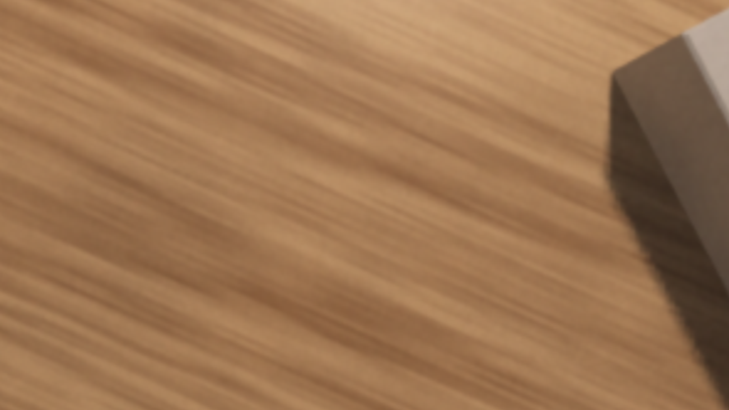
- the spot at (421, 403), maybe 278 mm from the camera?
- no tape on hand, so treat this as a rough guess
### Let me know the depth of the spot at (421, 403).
The depth is 238 mm.

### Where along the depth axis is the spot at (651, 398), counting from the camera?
That's 240 mm.

